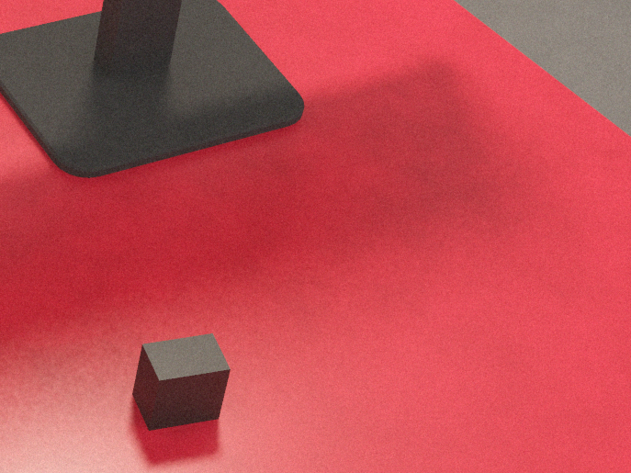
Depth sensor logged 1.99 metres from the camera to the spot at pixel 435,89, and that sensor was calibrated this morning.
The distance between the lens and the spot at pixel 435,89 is 1.99 metres.
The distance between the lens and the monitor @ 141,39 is 1.9 metres.
